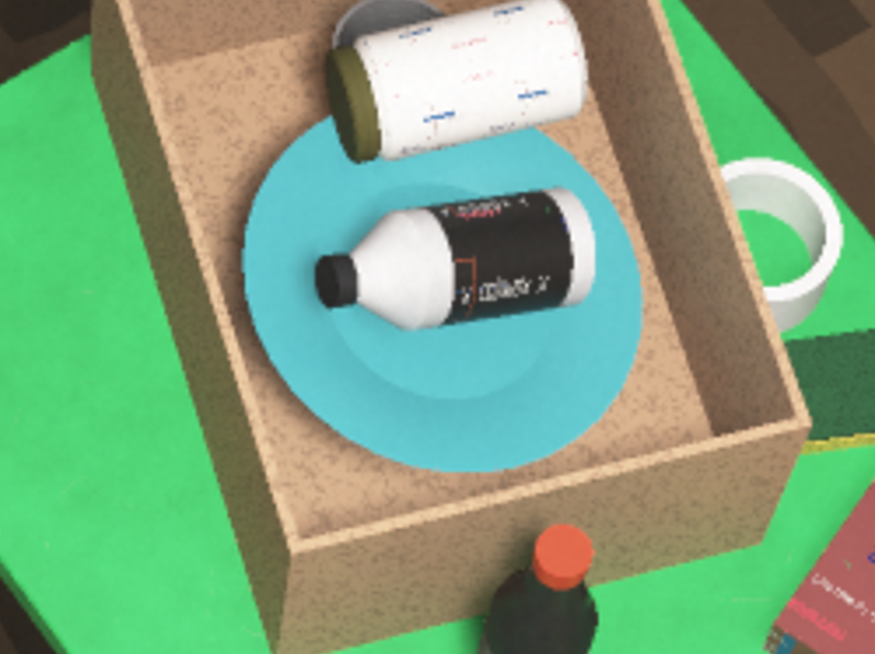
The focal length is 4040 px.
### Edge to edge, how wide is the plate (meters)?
0.24 m

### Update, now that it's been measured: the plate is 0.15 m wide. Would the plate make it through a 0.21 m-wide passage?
yep

